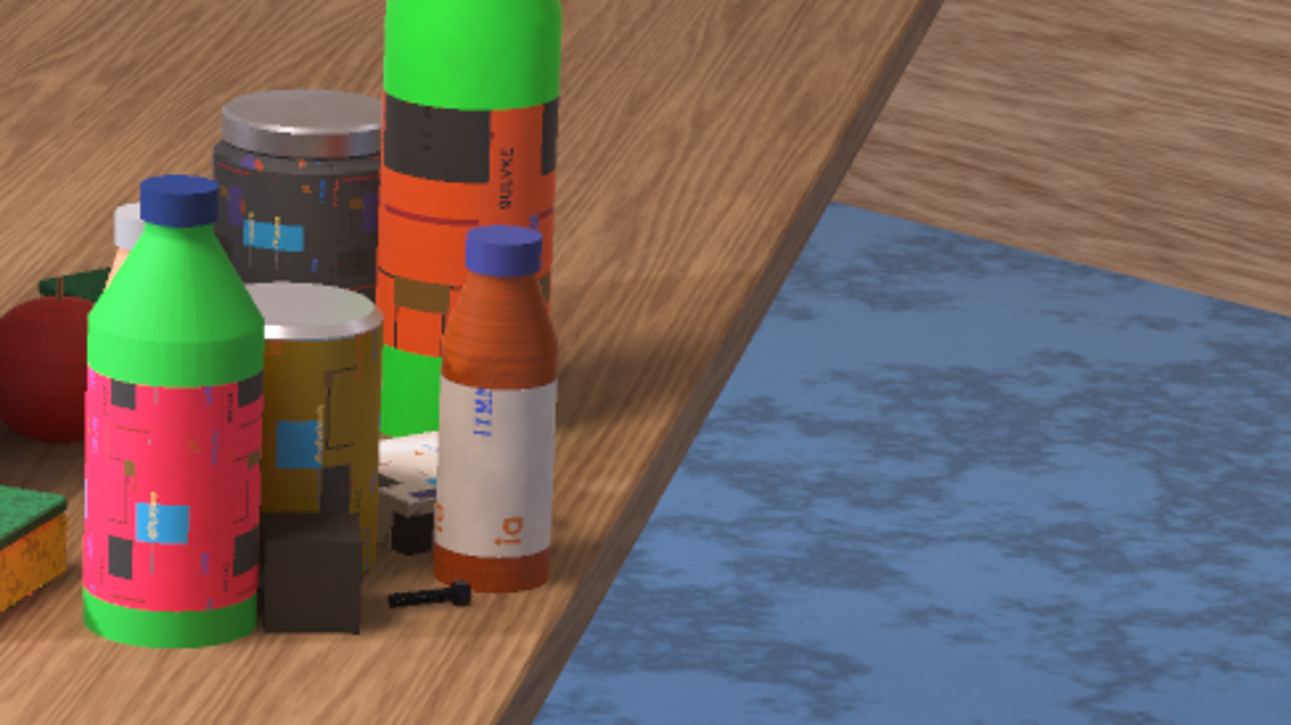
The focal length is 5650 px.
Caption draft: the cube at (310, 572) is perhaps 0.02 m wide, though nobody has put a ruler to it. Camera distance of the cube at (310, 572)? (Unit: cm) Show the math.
True size ~ 3.9 cm
Edge pixels: (260, 572), (361, 572)
Size in pixels = 361 - 260 = 101 px
Distance = focal length * true size / size in pixels = 5650 * 3.9 / 101 = 218.2 cm
